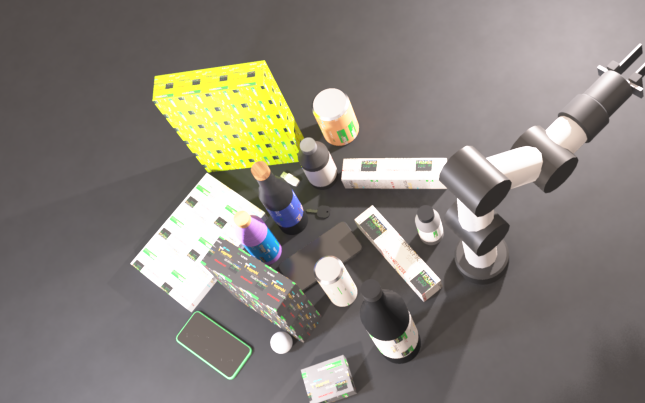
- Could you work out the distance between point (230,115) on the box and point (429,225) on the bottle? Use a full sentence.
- A straight line from point (230,115) on the box to point (429,225) on the bottle would be 0.4m long.
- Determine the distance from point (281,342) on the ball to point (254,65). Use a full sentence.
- Taking depth into account, point (281,342) on the ball and point (254,65) are 0.5m apart.
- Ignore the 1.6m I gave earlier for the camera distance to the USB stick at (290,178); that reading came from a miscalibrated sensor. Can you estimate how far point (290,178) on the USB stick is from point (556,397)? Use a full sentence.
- The direct distance between point (290,178) on the USB stick and point (556,397) works out to 0.7m.
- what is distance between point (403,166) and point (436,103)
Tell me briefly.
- Measured in 3D, the distance from point (403,166) to point (436,103) is 0.2m.
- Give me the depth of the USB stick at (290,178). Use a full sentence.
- The distance from the camera to the USB stick at (290,178) is 1.7m.
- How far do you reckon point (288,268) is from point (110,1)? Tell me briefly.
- The straight-line distance between point (288,268) and point (110,1) is 0.9m.
